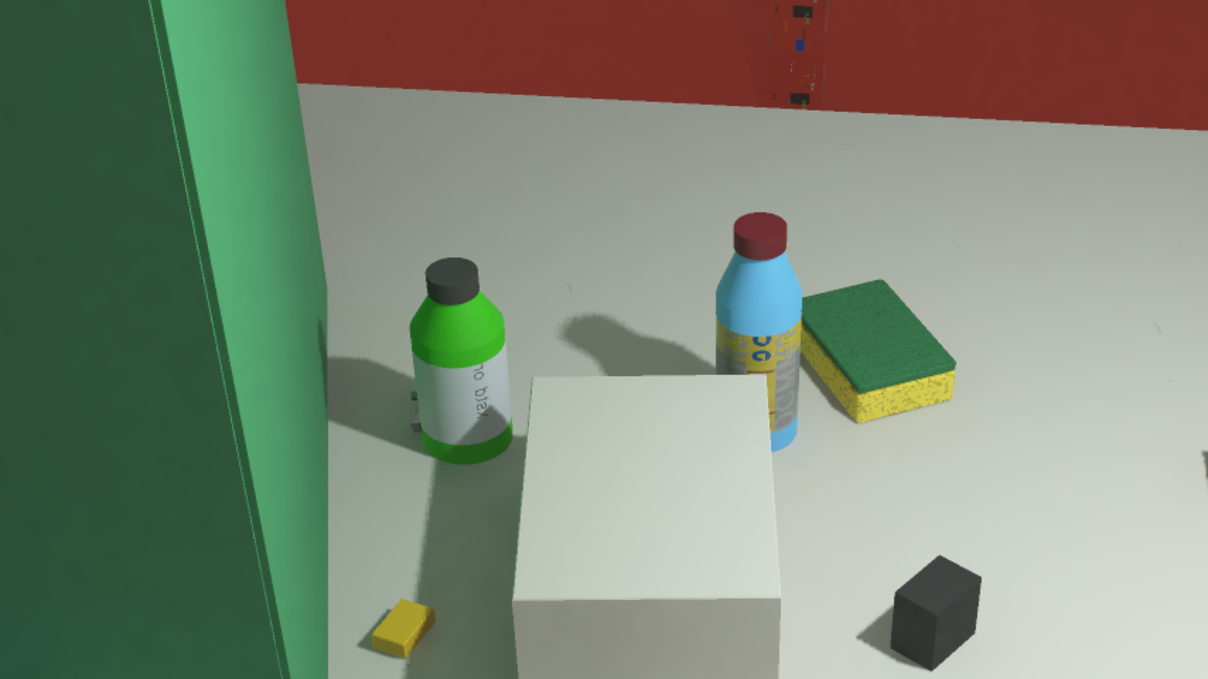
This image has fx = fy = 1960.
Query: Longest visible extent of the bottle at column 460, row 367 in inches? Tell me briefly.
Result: It's 4.9 in long.
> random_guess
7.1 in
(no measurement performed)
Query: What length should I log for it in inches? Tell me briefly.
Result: Roughly 4.9 in at its longest.
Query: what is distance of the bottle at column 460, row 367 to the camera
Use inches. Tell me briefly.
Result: Looks like 44.3 in.
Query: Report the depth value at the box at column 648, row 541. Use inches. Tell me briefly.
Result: About 39.4 in from the camera.
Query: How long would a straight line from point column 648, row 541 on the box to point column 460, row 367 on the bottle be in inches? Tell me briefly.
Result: Roughly 7.5 in.
